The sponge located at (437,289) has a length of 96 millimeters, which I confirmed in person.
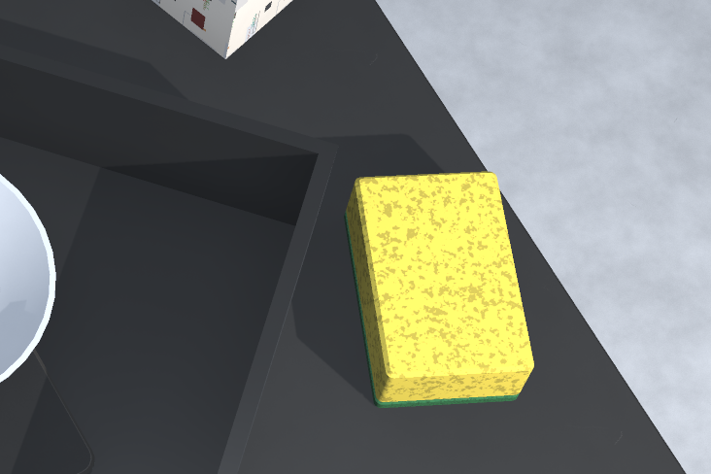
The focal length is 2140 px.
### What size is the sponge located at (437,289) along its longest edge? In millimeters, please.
96 millimeters.

